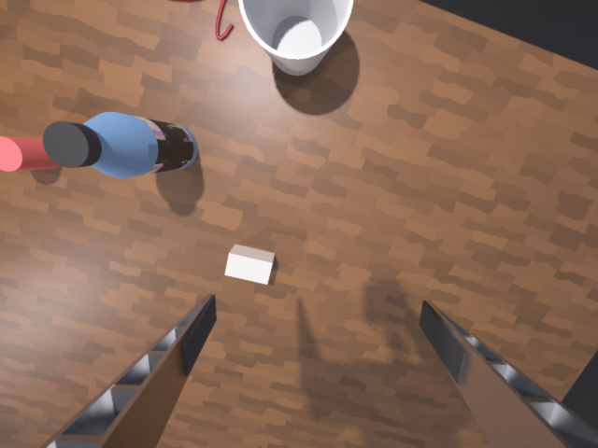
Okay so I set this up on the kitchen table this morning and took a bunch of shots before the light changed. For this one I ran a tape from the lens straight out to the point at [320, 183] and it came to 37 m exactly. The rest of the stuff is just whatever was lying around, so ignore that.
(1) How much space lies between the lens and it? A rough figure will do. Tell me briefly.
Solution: I think there's been a mix-up: it looks like 37 centimetres, not 37 m.
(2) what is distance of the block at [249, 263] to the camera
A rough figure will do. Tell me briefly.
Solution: 36 centimetres or so.
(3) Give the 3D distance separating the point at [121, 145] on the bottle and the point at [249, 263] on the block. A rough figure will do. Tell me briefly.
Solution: 20 centimetres
